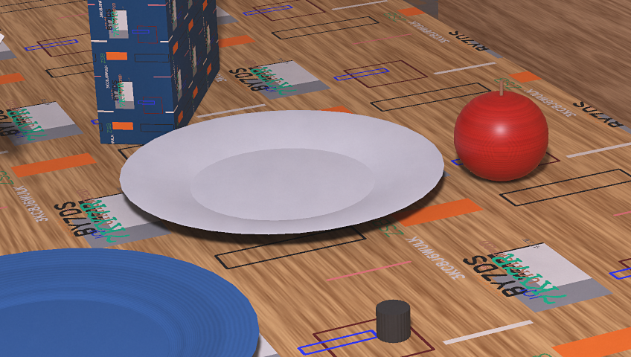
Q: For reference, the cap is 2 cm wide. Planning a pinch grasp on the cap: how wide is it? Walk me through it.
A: Real size ≈ 2.0 cm (as stated)
There's nothing to calculate: the width is 2.0 cm.
